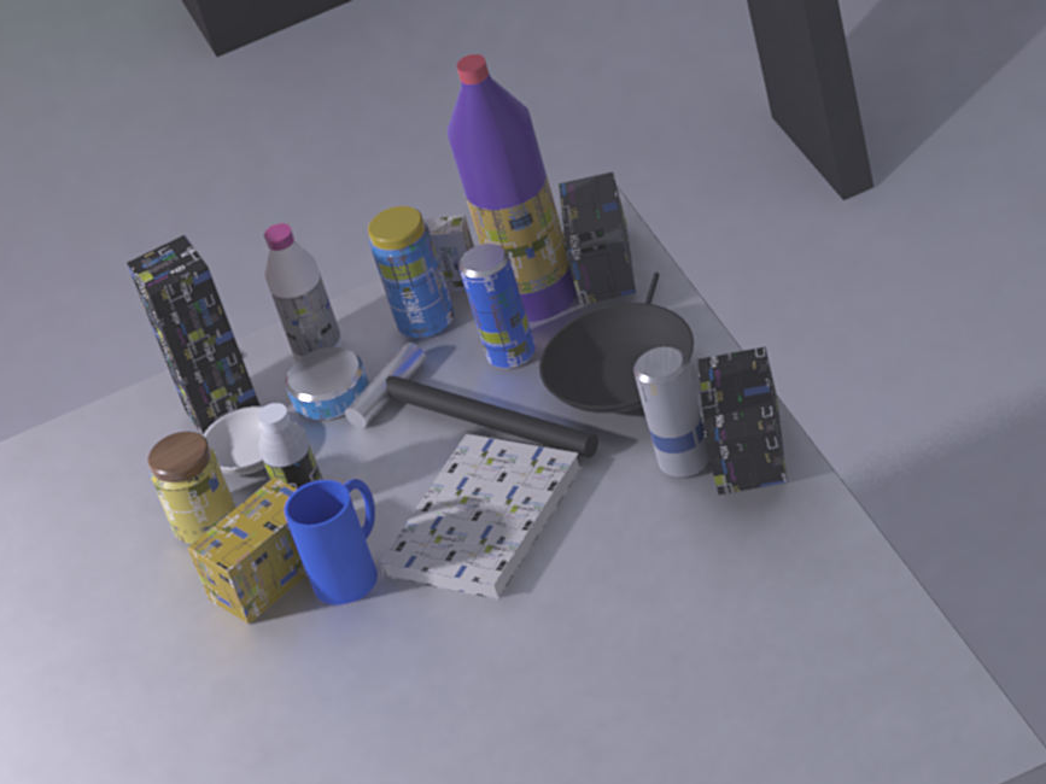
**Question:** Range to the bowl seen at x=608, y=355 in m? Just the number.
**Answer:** 3.41

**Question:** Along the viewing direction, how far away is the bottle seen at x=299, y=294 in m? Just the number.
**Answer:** 3.44

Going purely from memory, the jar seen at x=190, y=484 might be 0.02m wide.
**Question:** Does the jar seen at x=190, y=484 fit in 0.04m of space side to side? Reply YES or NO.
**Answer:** NO

